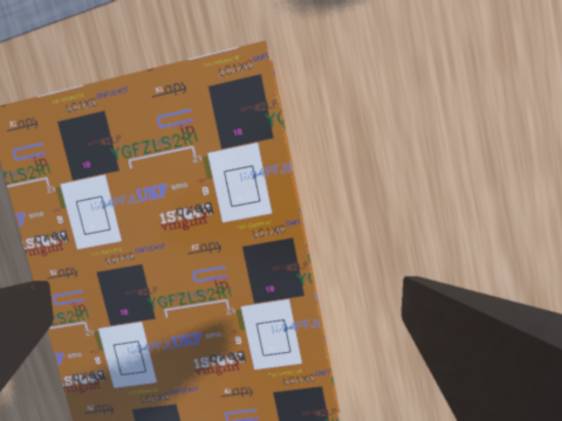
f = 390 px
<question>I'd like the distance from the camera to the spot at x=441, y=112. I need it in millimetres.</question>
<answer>182 mm.</answer>
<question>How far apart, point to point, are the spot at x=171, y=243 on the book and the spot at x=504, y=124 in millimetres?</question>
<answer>156 mm.</answer>
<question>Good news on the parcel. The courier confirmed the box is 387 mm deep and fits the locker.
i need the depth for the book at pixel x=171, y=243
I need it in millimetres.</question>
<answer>163 mm.</answer>
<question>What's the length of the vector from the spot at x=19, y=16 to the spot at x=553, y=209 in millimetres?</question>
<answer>268 mm.</answer>
